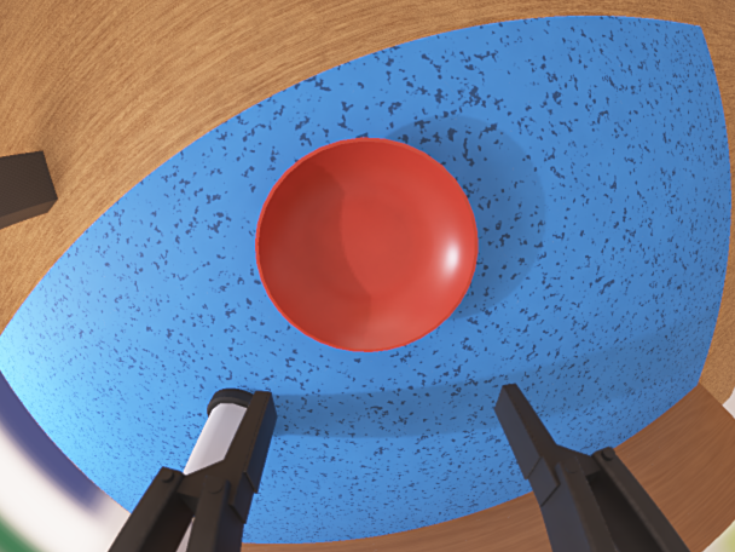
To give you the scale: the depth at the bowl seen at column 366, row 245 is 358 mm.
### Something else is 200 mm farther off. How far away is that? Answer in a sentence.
It works out to 558 mm.

